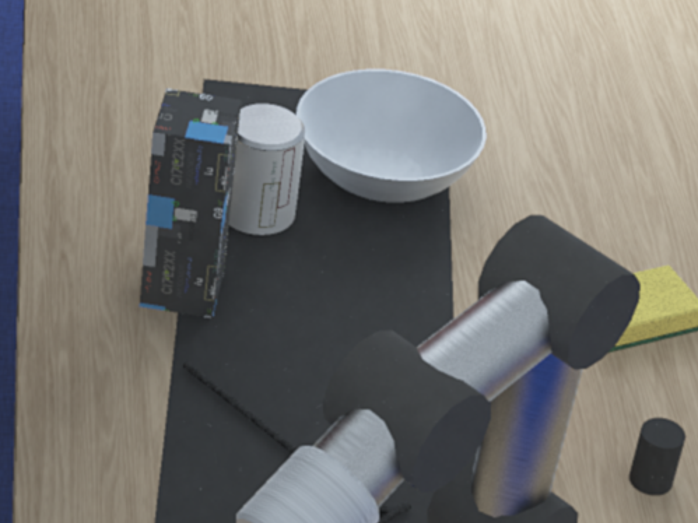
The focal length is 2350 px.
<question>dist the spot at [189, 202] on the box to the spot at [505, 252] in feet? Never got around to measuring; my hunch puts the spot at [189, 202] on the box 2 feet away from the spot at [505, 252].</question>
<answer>Roughly 1.6 feet.</answer>
